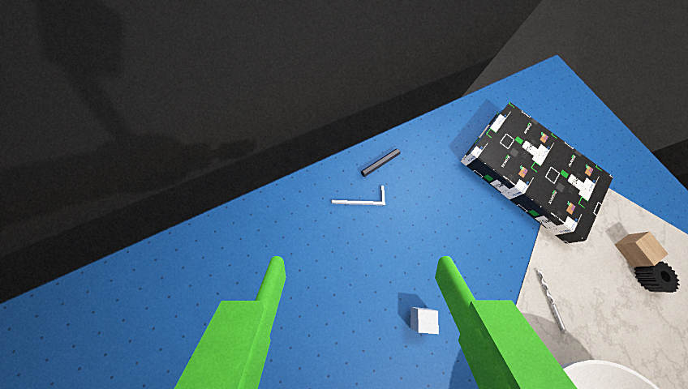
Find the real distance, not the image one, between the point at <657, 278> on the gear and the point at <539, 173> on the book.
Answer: about 19.3 cm
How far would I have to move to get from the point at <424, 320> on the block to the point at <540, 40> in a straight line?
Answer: about 202.1 cm
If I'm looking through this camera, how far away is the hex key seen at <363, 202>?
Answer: about 31.3 cm
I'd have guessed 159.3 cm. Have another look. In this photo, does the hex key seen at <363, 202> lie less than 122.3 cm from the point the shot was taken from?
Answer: yes
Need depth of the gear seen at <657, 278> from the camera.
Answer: about 31.7 cm
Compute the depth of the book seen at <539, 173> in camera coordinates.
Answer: about 33.7 cm
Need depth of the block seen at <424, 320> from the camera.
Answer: about 26 cm
